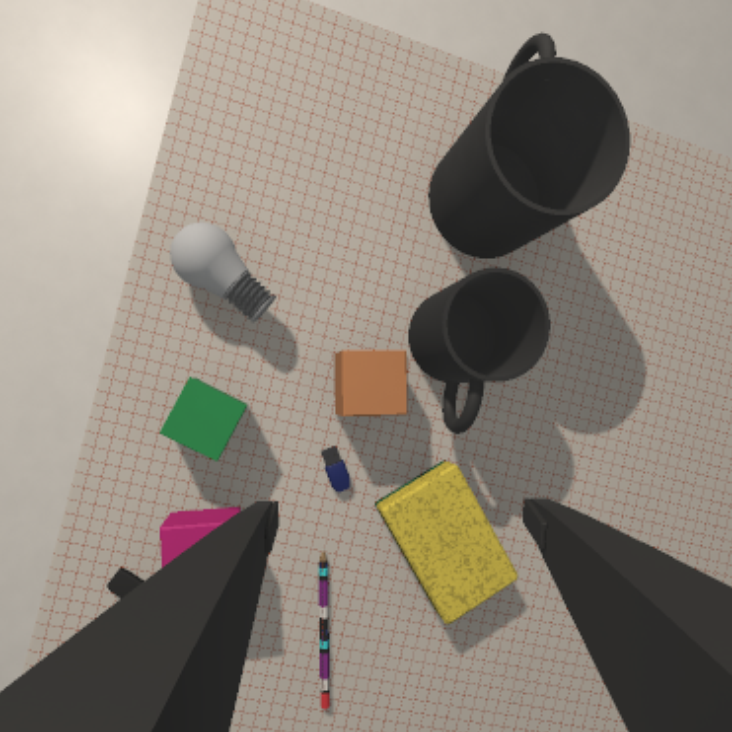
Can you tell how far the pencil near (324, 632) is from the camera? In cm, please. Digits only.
40.5
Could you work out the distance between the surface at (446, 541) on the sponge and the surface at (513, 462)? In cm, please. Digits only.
8.7
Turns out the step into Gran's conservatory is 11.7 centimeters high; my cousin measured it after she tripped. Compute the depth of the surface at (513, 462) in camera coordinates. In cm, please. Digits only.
44.4
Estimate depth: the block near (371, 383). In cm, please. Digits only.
38.1
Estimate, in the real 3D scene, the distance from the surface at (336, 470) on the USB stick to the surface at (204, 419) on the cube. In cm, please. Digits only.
10.4
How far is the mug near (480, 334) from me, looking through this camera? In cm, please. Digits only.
43.9
